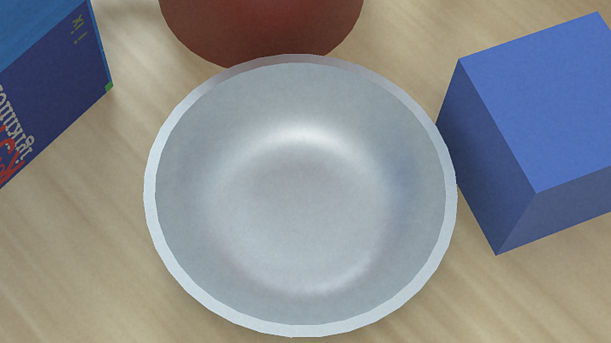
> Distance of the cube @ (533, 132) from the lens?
About 8.8 inches.
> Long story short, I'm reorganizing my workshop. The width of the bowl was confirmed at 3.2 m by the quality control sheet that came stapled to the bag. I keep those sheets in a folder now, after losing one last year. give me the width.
It looks closer to 3.2 inches, so I'd double-check that 3.2 m.
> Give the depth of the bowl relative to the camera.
The depth is 10.1 inches.
